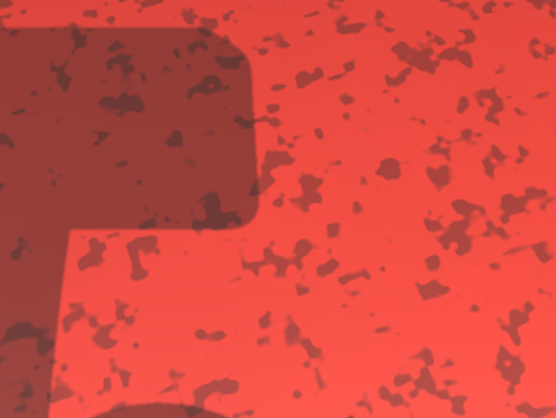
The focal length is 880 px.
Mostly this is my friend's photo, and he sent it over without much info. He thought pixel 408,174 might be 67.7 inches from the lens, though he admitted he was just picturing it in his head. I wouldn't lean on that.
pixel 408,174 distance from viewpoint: 10.3 inches
